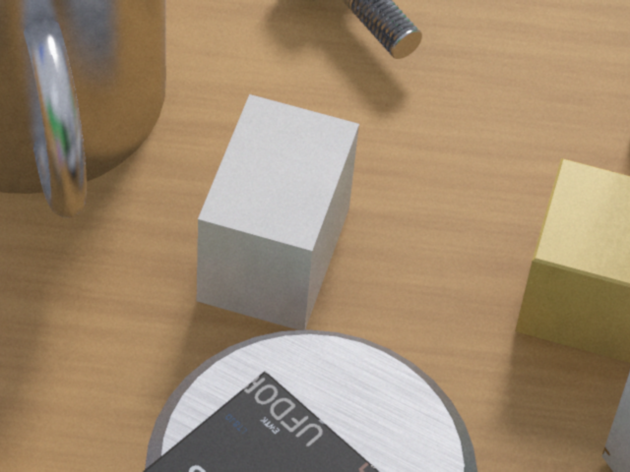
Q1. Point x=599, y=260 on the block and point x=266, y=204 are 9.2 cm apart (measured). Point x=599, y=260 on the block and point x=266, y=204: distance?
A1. 9.2 cm

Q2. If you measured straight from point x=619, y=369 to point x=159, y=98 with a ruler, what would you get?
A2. 15.9 cm

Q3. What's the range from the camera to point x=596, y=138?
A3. 65.3 cm

